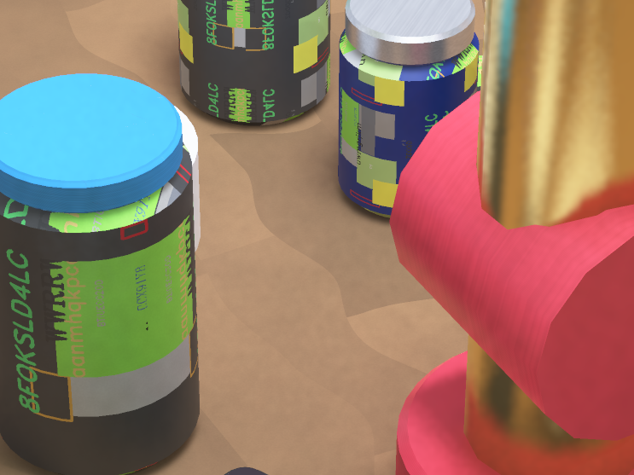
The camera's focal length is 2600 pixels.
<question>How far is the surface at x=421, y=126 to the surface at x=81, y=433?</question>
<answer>roughly 23cm</answer>
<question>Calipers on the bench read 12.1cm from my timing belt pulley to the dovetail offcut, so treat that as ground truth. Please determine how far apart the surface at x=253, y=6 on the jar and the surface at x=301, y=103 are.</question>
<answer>roughly 6.4cm</answer>
